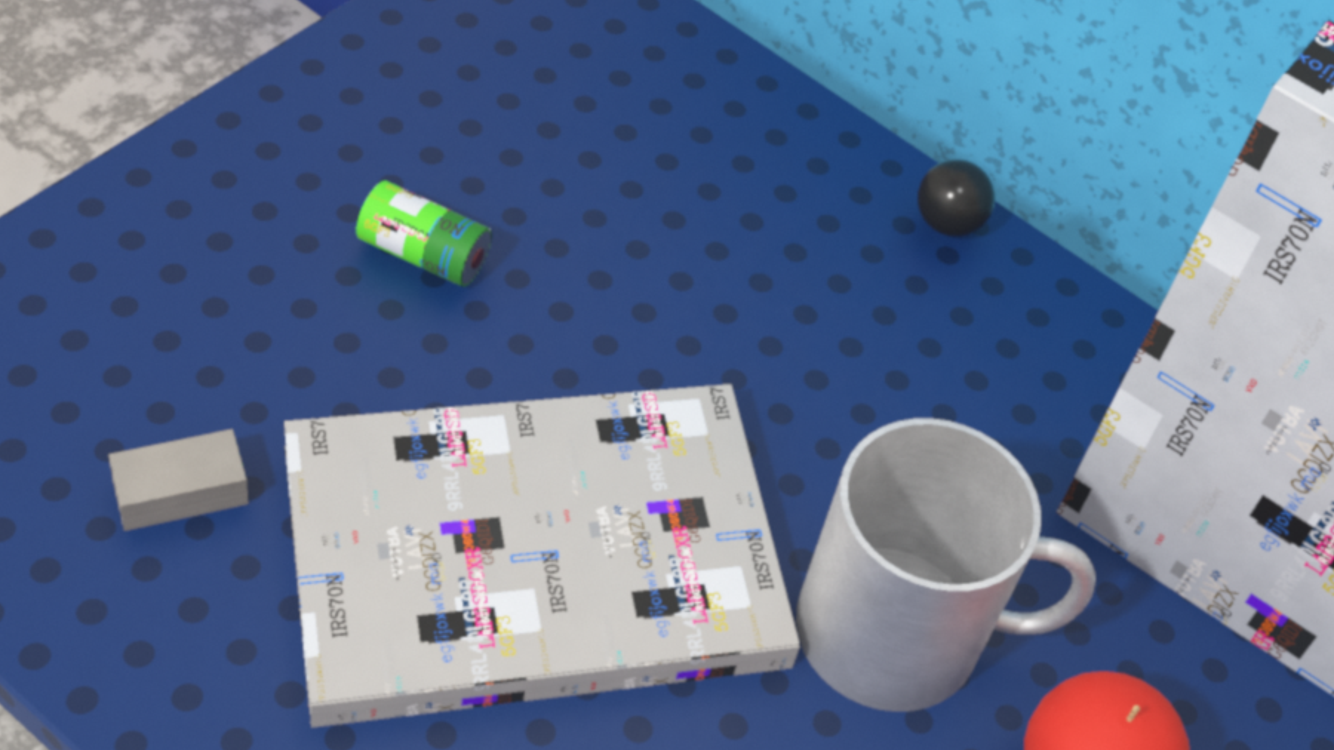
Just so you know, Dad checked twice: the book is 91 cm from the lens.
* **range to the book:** 91 cm
